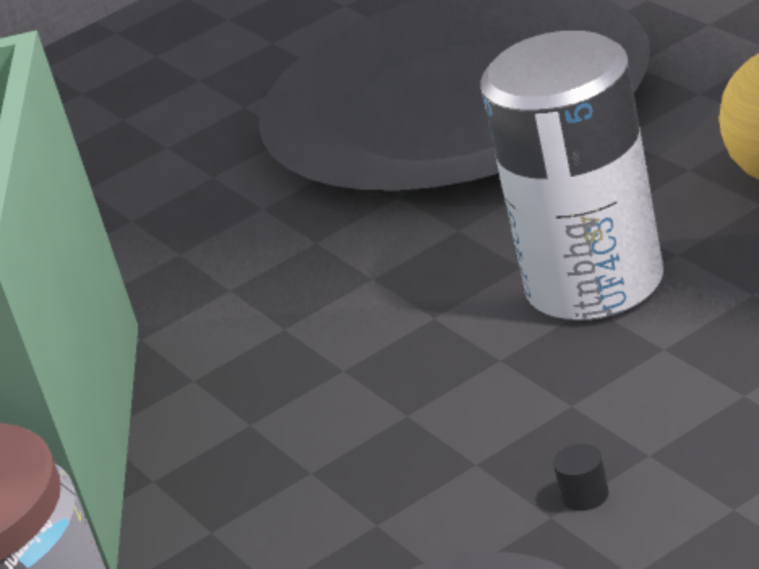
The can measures 0.06 m across.
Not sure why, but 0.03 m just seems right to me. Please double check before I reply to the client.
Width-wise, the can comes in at 0.06 m.
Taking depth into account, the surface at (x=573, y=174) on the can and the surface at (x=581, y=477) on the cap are 0.15 m apart.
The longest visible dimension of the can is 0.13 m.
